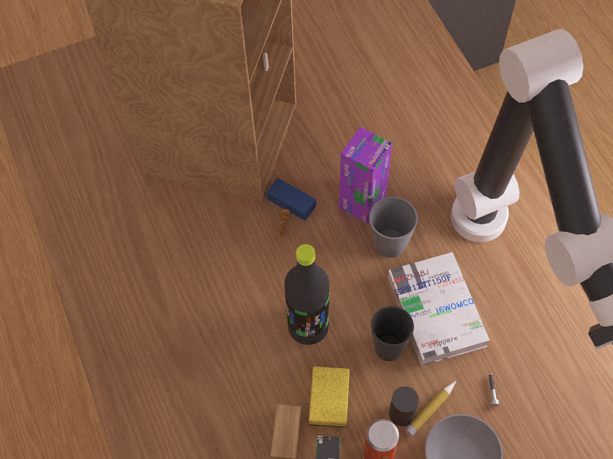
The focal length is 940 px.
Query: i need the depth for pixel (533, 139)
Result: About 2.7 m.
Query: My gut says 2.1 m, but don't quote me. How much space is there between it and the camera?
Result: About 2.7 m.
